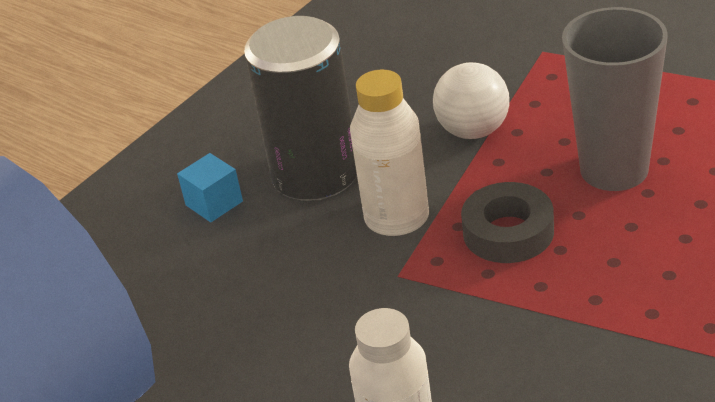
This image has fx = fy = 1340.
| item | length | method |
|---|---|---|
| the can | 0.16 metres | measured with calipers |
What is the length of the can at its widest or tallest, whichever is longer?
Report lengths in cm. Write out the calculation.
Actual span: about 16.0 cm (given)
So the length is 16.0 cm.
